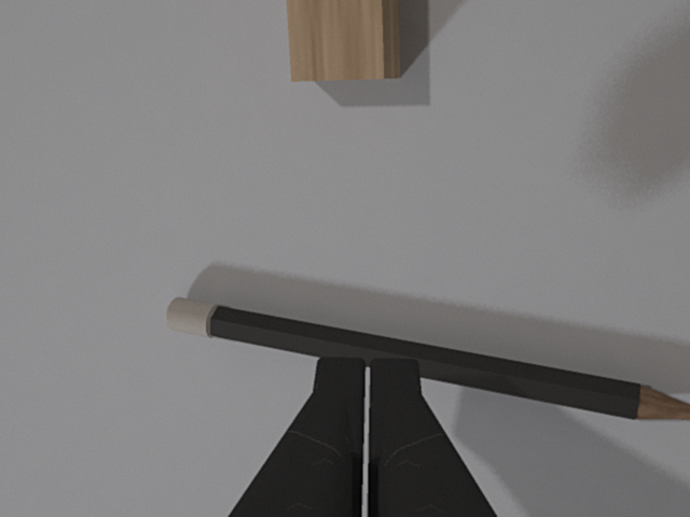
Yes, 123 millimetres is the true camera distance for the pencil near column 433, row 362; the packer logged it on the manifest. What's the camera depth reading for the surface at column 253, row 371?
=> 144 millimetres
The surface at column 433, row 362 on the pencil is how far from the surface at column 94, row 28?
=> 91 millimetres
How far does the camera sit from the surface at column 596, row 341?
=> 119 millimetres
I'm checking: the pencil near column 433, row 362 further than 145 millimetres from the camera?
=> No
